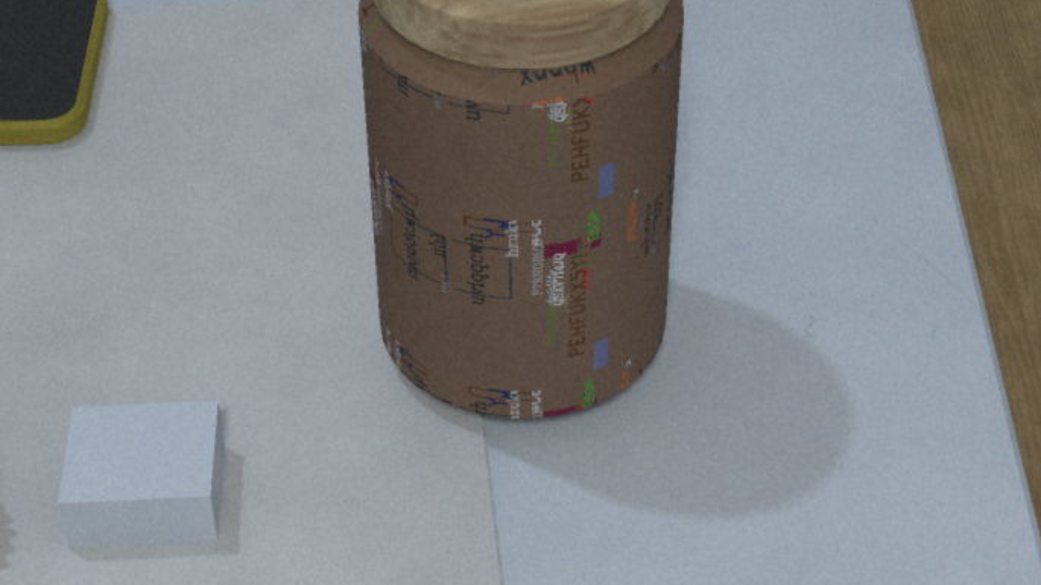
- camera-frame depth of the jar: 41.7cm.
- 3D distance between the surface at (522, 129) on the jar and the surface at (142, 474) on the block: 11.5cm.
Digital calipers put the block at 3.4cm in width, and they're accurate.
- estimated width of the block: 3.4cm.
